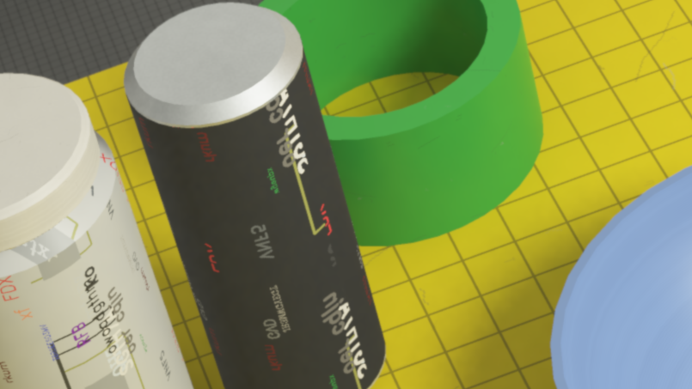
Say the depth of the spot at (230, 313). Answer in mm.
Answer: About 886 mm from the camera.
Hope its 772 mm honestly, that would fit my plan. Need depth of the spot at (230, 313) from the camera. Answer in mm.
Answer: 886 mm or so.
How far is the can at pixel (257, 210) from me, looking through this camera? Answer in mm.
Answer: It's roughly 854 mm from the lens.
